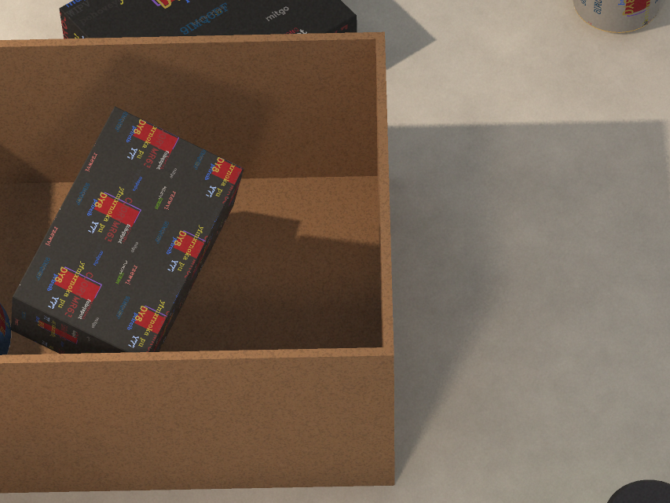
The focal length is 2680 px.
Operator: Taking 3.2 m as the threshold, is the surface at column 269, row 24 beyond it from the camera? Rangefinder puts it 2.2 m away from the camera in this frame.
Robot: No
